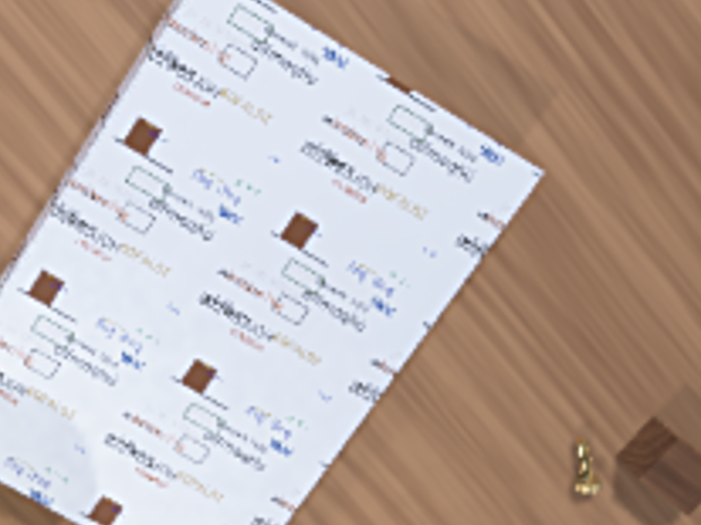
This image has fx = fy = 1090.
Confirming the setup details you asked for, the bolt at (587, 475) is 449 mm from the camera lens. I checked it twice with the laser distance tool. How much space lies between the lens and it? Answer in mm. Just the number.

449

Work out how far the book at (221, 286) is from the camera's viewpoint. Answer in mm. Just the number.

374

